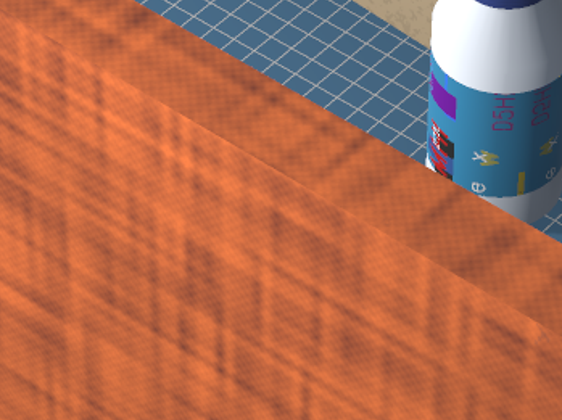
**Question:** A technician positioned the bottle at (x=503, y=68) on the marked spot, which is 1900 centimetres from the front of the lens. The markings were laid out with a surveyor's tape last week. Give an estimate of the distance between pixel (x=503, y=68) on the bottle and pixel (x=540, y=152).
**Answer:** ~4 centimetres.

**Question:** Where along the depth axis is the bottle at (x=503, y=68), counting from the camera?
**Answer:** 1900 centimetres can't be right. It looks like about 101 centimetres.

